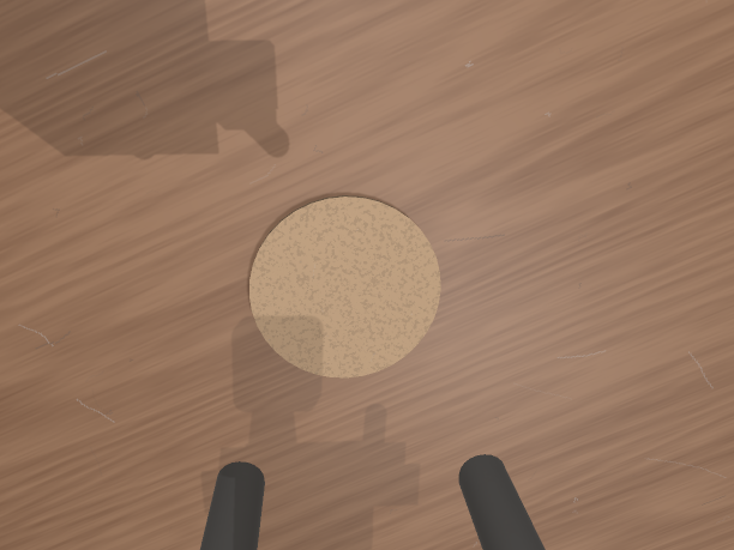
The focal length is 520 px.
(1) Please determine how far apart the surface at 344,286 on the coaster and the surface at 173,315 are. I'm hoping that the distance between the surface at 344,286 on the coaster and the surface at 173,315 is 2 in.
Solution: roughly 3.5 in
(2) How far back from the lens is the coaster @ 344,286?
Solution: That's 10.4 in.
